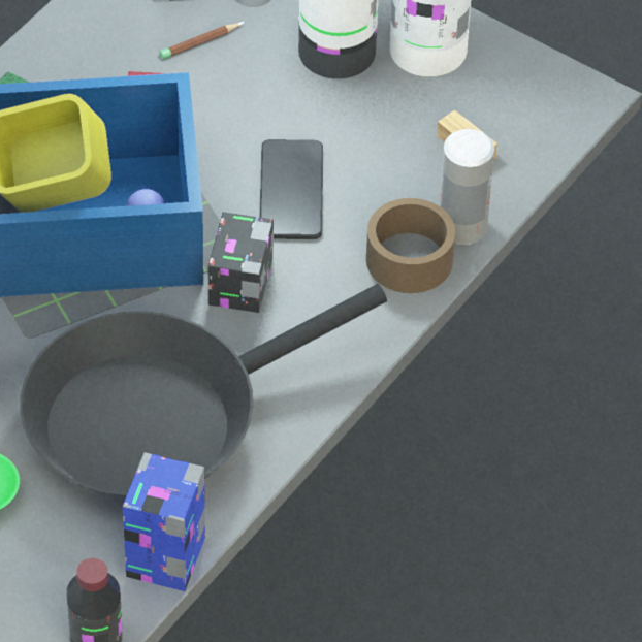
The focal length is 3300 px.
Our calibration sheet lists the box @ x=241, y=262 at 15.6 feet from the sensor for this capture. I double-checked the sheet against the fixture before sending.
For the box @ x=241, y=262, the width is 0.3 feet.
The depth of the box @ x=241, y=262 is 15.6 feet.
